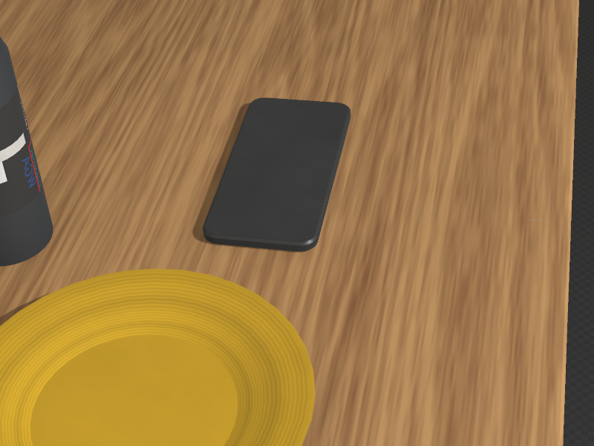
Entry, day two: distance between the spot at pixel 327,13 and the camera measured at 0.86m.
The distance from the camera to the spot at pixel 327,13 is 0.86m.
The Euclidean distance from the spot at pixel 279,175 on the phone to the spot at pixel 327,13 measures 0.199m.
